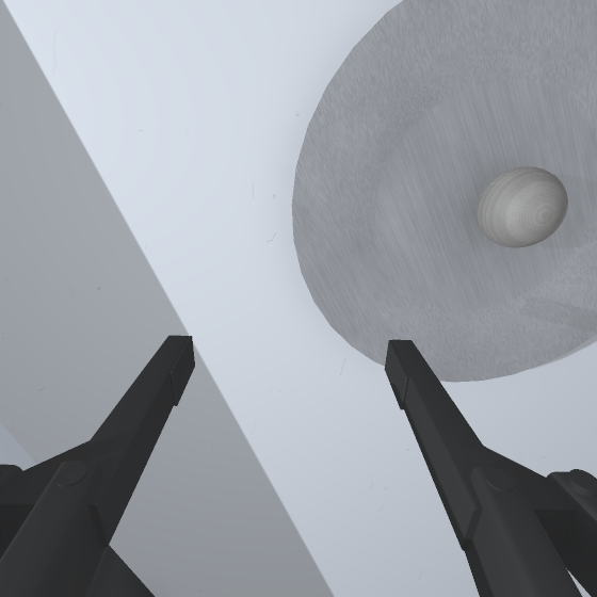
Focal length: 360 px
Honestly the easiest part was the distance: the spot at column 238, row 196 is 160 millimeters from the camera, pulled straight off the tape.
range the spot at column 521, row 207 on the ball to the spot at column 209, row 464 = 212 millimeters
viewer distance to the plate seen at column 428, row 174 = 156 millimeters
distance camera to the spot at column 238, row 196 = 160 millimeters
